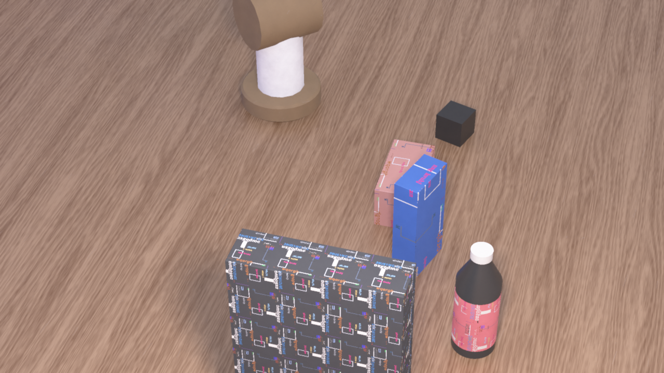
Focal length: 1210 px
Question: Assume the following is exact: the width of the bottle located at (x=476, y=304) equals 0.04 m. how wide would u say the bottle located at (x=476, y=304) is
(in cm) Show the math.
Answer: Physical span = 4.0 cm (from the question)
So the width is 4.0 cm.
